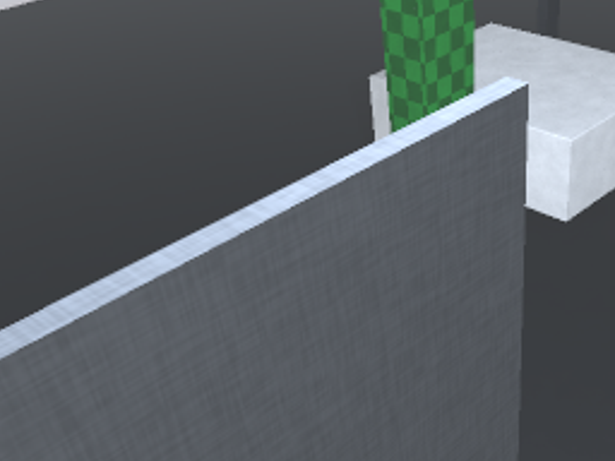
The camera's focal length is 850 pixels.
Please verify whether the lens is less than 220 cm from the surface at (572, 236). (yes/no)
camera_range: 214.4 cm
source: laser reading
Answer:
yes
